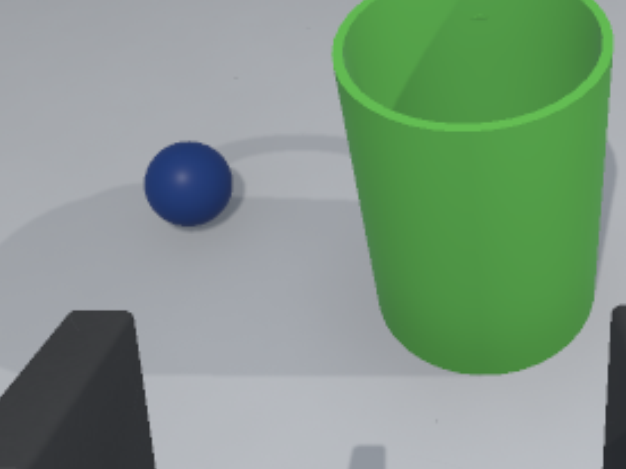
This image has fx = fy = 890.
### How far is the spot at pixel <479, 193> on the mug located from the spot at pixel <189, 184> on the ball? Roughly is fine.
Approx. 14 centimetres.

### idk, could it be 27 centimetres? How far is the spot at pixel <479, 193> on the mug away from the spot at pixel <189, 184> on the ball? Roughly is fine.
Approx. 14 centimetres.

